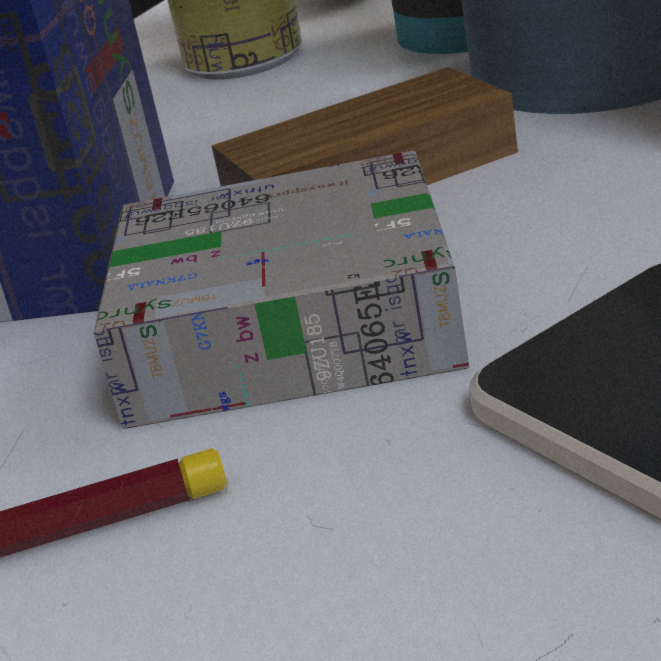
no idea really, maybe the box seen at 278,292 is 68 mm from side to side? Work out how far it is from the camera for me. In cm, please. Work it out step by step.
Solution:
True size ≈ 8.2 cm
Edges: (96, 320), (451, 257)
Apparent size = √((451 − 96)² + (320 − 257)²) = 361 px
Focal length ≈ 1220 px
Depth = focal length × true size / apparent size = 1220 × 8.2 / 361 = 27.7 cm
